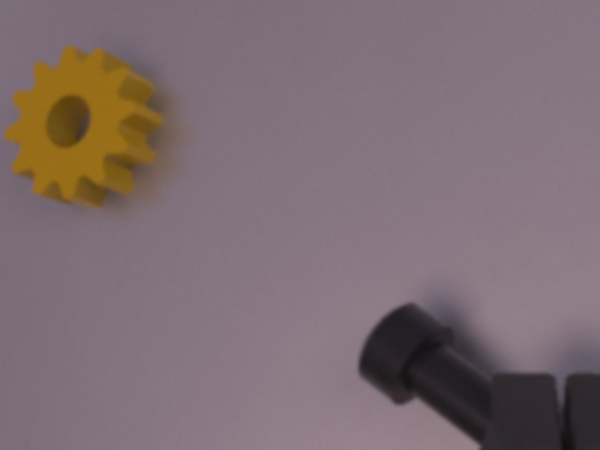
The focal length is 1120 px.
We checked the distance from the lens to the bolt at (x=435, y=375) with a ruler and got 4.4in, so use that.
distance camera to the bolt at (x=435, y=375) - 4.4in
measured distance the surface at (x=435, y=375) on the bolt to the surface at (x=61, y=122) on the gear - 2.5in
